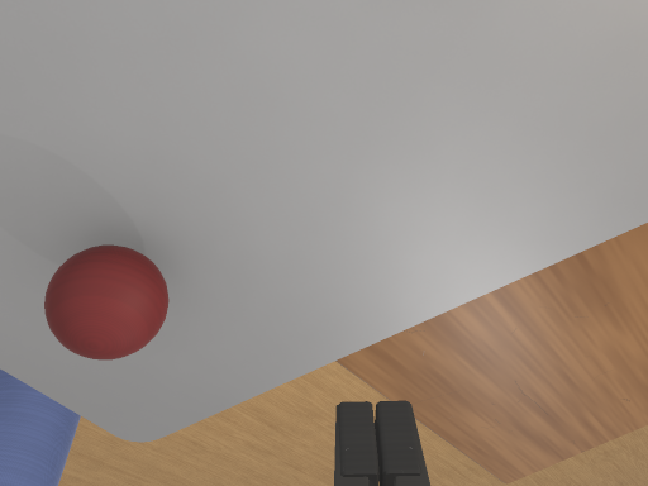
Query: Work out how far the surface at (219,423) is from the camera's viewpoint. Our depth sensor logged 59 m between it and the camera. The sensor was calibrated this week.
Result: About 58.8 inches, going by the photo. Is 59 m a typo?
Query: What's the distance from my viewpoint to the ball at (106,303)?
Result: 6.3 inches
